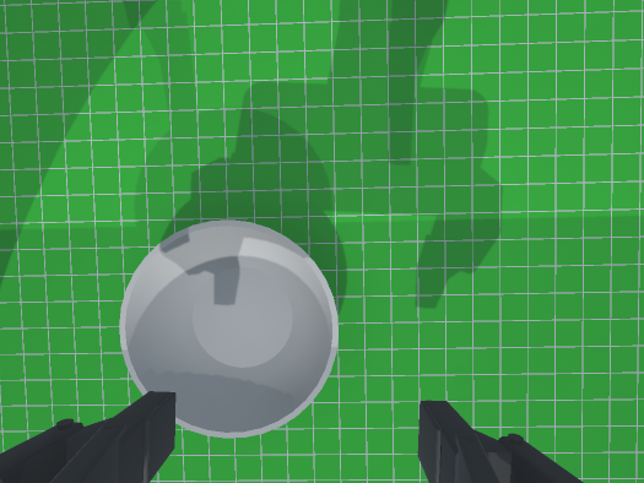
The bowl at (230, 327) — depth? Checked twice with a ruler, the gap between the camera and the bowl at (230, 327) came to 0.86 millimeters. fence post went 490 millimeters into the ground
0.86 millimeters can't be right. It looks like about 208 millimeters.
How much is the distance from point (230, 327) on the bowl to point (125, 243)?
~80 millimeters.
